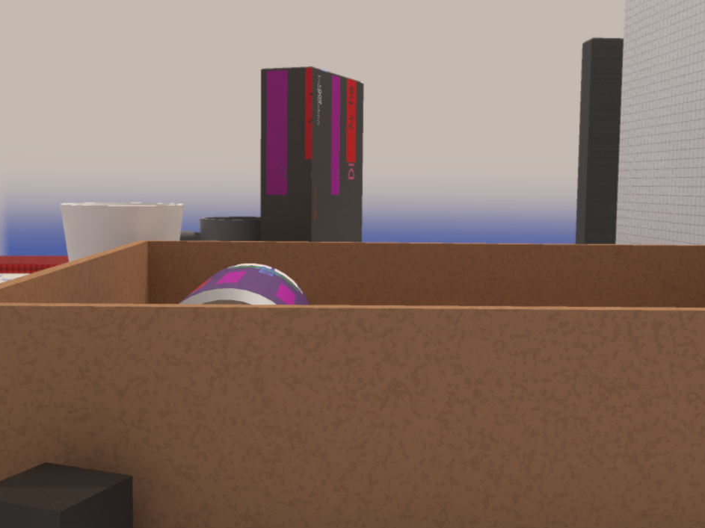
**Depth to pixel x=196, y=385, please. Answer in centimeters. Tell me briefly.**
The depth of pixel x=196, y=385 is 26.3 cm.

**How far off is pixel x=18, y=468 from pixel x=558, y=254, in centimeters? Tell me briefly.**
Between pixel x=558, y=254 and pixel x=18, y=468, the distance is 37.9 cm.

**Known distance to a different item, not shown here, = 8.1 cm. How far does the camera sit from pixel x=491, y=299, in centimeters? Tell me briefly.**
The distance between the lens and pixel x=491, y=299 is 56.1 cm.

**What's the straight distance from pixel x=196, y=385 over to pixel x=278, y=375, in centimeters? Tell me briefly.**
The 3D distance between pixel x=196, y=385 and pixel x=278, y=375 comes to 2.4 cm.

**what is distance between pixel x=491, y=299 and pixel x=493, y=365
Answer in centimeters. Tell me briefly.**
Between pixel x=491, y=299 and pixel x=493, y=365, the distance is 29.9 cm.

